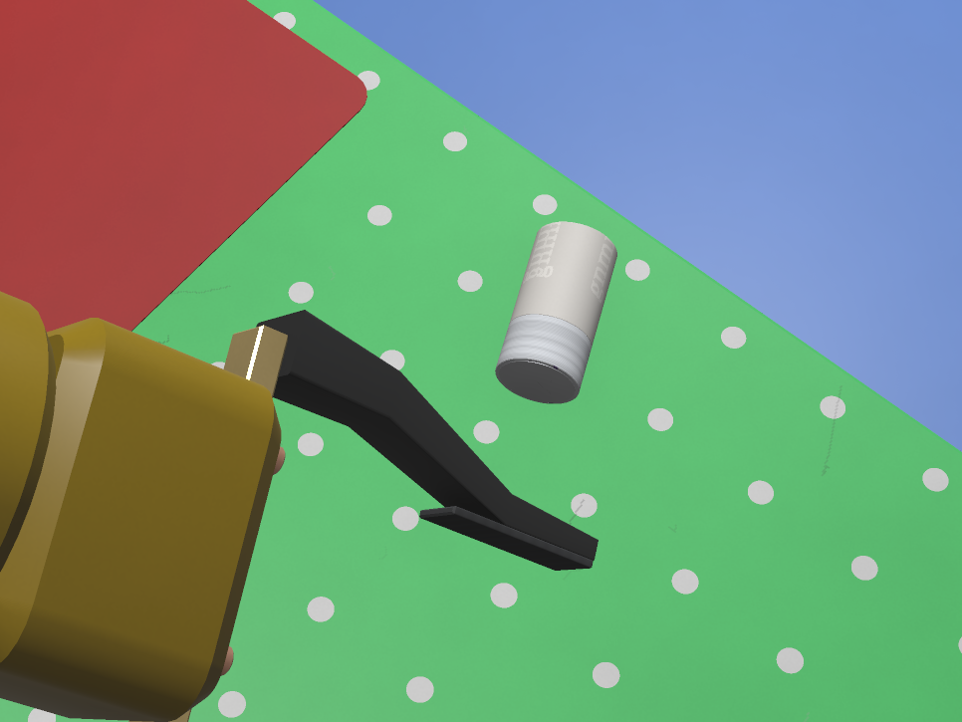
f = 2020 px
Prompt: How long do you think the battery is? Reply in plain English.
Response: The span of the battery along its longest direction is 5.6 cm.

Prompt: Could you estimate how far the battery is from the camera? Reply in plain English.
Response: The battery sits 59.9 cm from the camera.

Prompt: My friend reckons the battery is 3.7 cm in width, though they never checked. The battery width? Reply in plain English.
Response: The width across the battery works out to 2.6 cm.

